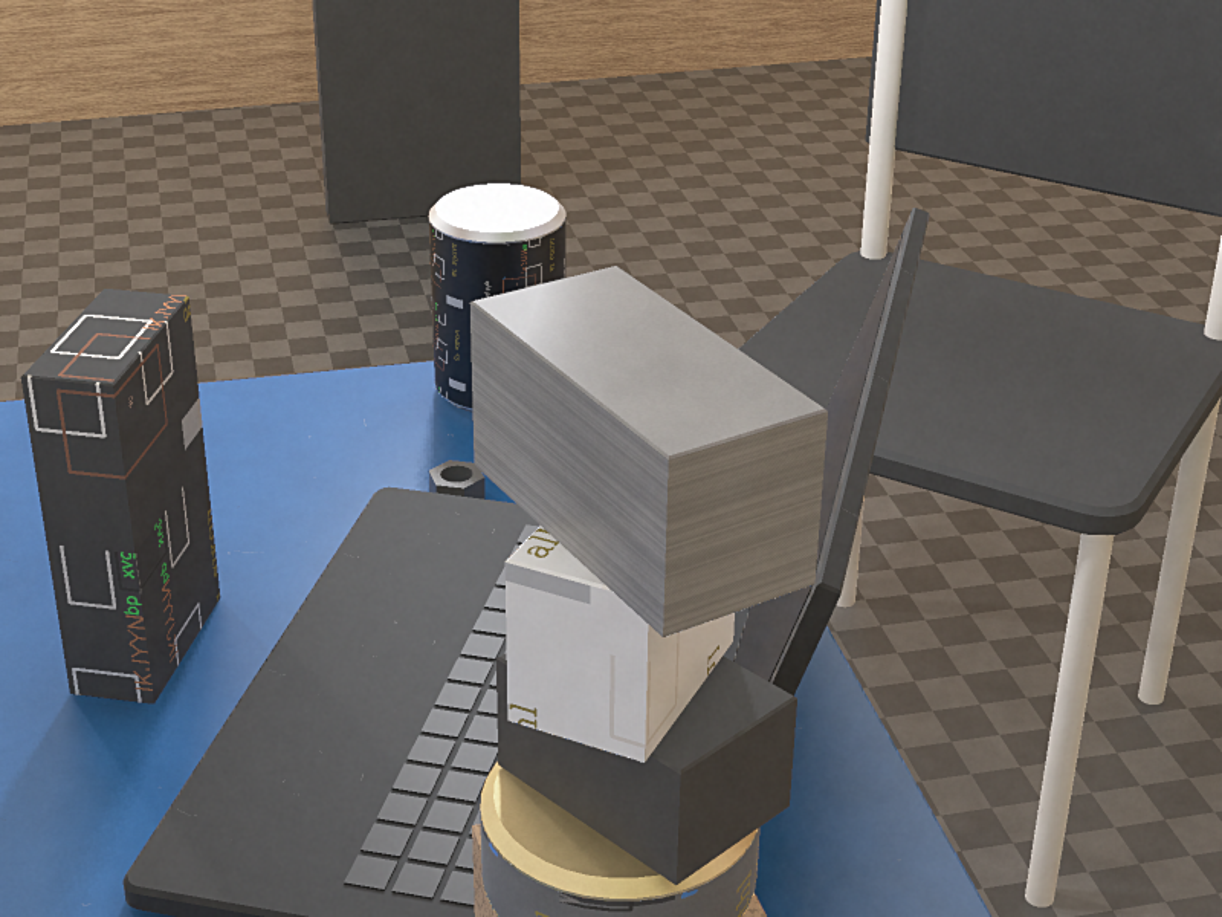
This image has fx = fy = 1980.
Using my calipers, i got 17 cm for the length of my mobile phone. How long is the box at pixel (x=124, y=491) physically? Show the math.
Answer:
Depth ≈ 85.4 cm
Endpoints: (100, 294), (143, 702)
Size in pixels = √((143 - 100)² + (702 - 294)²) = 410 px
Physical size = depth · size in pixels / focal length = 85.4 · 410 / 1980 = 17.7 cm
